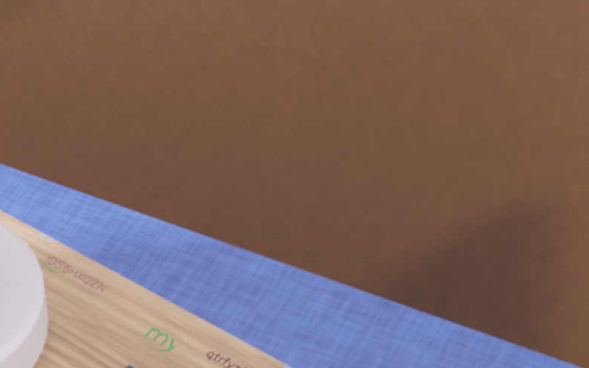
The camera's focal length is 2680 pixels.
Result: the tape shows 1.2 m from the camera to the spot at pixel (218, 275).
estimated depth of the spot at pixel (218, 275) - 1.2 m
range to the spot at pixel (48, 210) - 1.2 m
